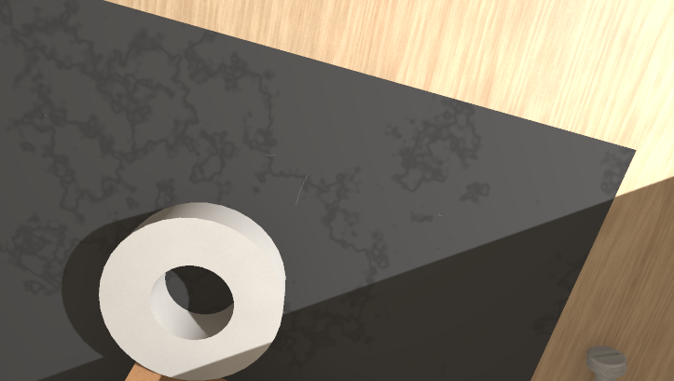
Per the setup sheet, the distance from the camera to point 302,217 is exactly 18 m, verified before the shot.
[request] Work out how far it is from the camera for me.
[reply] Roughly 18.4 cm. The 18 m figure must have the wrong number or unit.
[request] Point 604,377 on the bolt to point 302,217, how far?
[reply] roughly 15.2 cm
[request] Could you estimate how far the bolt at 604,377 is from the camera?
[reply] It's 20.2 cm away.
